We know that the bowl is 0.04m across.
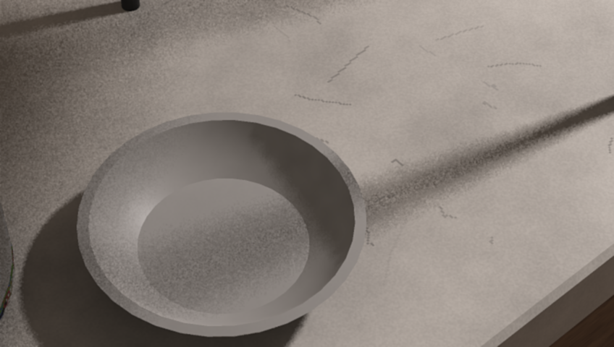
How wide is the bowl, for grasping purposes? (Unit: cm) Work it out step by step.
Real size = 4.0 cm, as given
No estimate is needed, so the answer is 4.0 cm.
